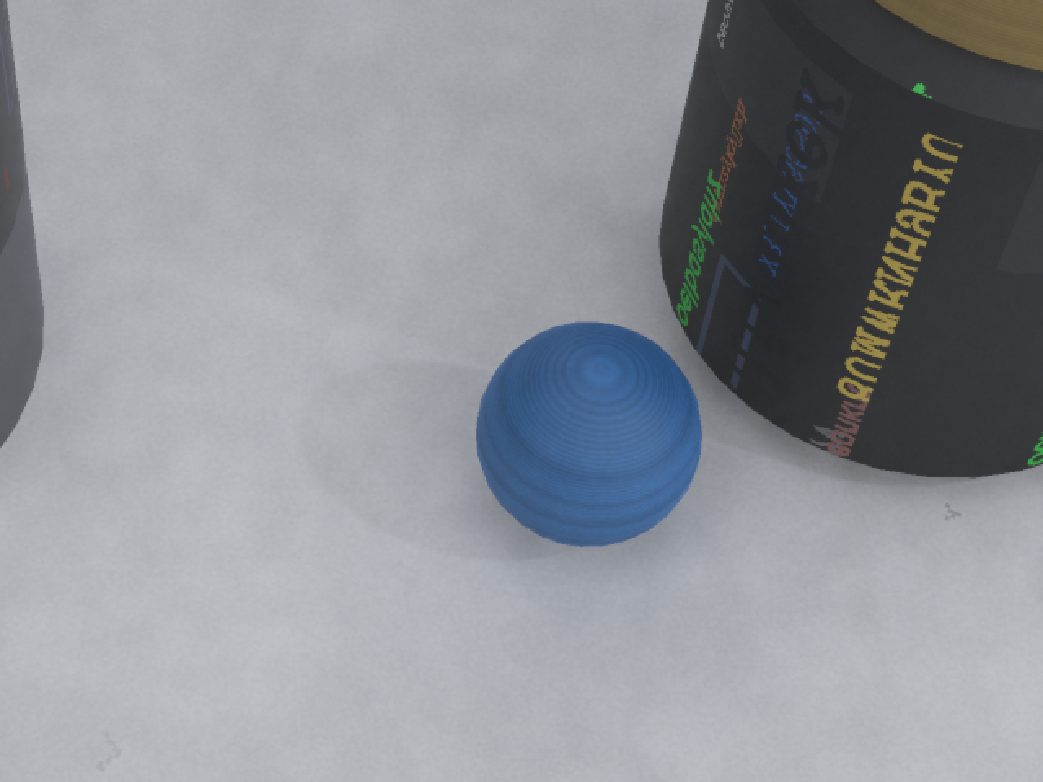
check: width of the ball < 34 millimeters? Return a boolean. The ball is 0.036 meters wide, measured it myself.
False
